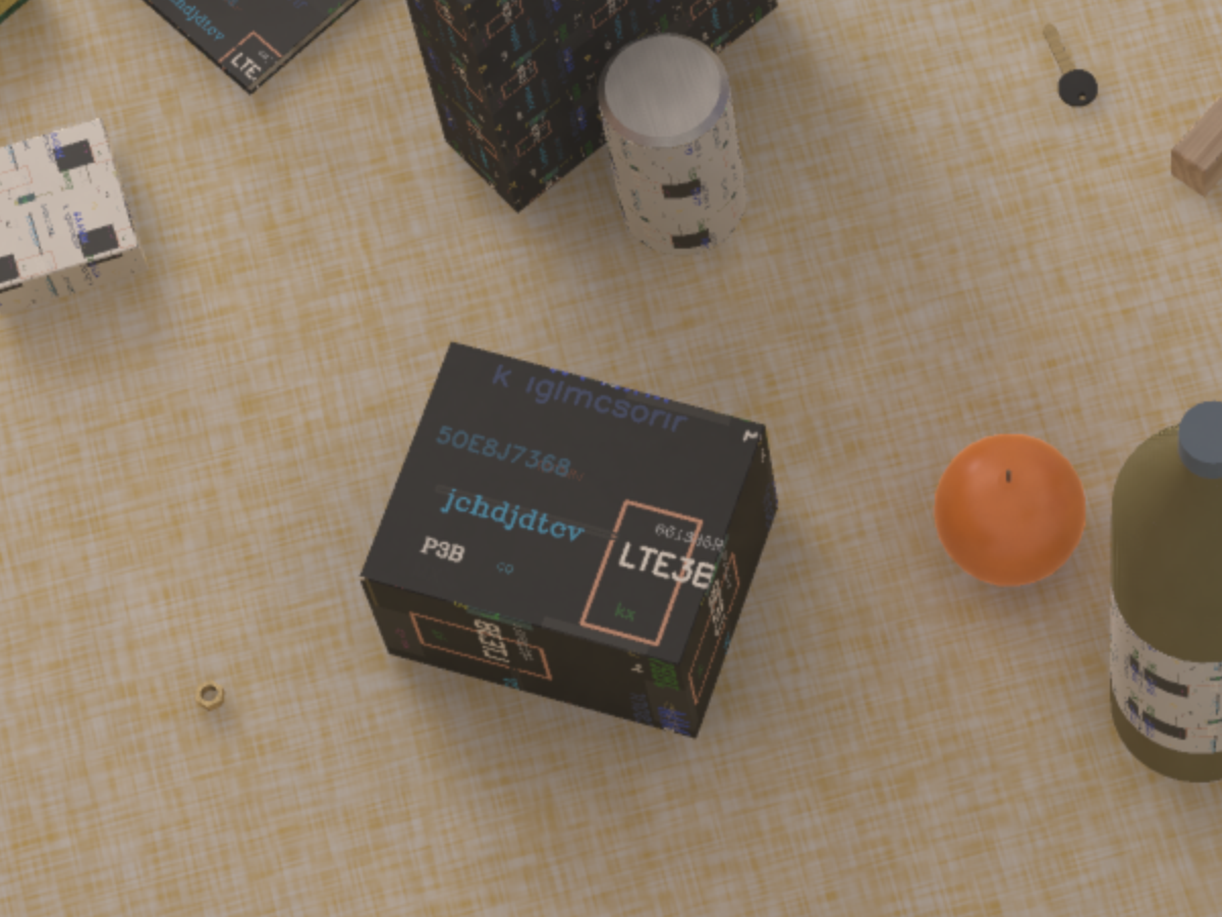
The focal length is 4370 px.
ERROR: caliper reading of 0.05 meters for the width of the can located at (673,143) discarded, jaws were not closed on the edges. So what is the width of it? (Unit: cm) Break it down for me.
Depth ≈ 219.9 cm
Endpoints: (609, 154), (736, 133)
Size in pixels = √((736 − 609)² + (154 − 133)²) = 129 px
Real size = depth × size in pixels / focal length = 219.9 × 129 / 4370 = 6.5 cm
